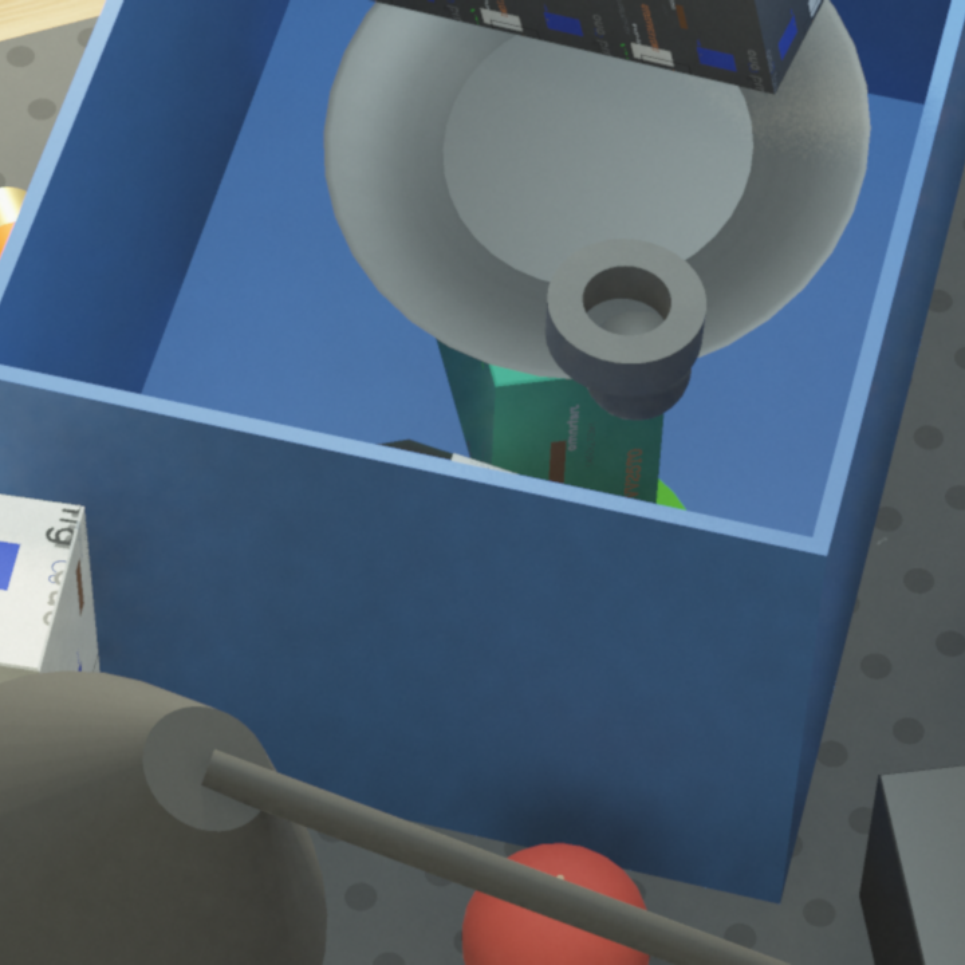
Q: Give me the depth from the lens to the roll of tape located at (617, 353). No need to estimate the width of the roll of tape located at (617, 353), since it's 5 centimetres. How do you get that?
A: Actual size = 5.0 cm (as stated)
Edges: (547, 307), (703, 327)
Size in pixels = √((703 − 547)² + (327 − 307)²) = 157 px
Focal length ≈ 4480 px
Depth = focal length × actual size / size in pixels = 4480 × 5.0 / 157 = 142.7 cm
